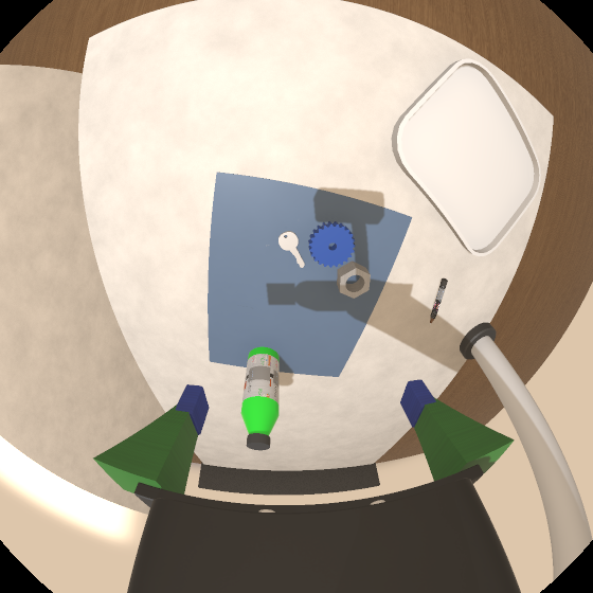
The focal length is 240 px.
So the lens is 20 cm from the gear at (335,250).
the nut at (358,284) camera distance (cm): 22.5
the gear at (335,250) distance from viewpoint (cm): 20
